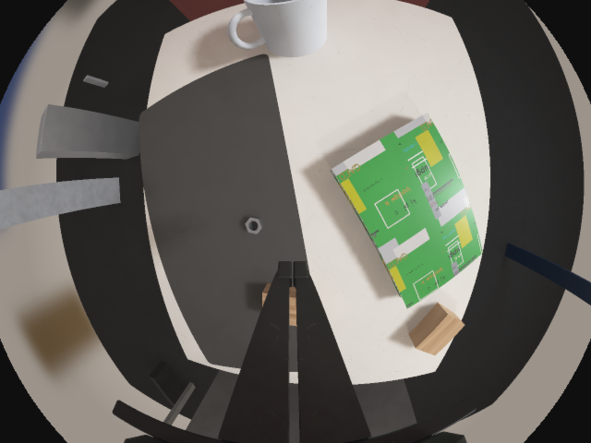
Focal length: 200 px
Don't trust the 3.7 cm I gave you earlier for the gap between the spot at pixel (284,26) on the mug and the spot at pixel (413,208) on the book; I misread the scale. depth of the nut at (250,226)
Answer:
24.6 cm
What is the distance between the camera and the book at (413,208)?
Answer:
19.1 cm
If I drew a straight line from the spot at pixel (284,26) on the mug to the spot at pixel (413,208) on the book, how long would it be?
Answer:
24.5 cm
